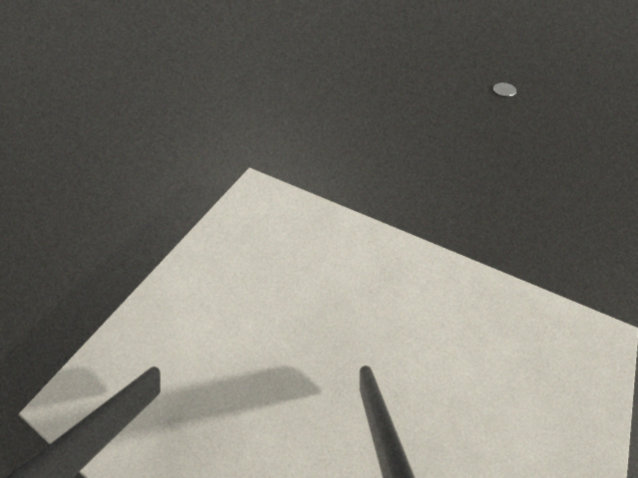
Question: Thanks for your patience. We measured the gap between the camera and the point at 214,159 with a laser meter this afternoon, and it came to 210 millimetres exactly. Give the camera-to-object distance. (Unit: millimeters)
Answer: 210

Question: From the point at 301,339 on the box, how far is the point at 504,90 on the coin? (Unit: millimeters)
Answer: 221

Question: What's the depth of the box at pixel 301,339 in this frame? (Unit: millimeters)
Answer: 126

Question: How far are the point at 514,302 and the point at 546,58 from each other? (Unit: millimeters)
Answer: 225

